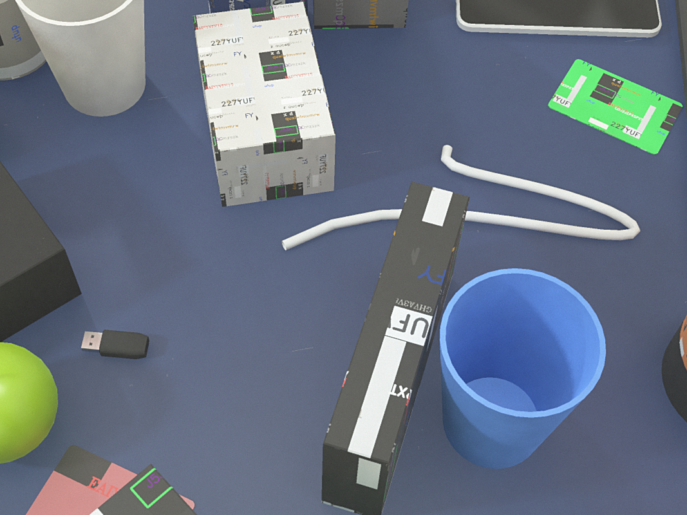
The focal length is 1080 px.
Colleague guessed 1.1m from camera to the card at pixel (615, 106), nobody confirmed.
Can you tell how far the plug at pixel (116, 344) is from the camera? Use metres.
0.675
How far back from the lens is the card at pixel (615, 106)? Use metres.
0.795
